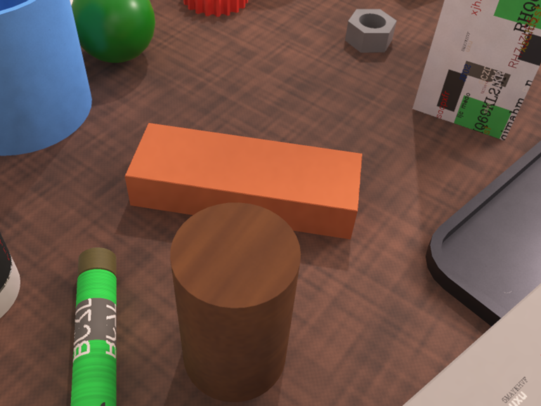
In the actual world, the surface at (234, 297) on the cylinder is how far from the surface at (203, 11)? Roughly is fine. 0.32 meters.
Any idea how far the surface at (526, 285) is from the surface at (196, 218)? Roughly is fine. 0.18 meters.
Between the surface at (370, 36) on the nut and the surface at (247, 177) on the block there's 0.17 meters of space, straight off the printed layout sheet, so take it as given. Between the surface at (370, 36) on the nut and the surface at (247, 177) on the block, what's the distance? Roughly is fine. 0.17 meters.
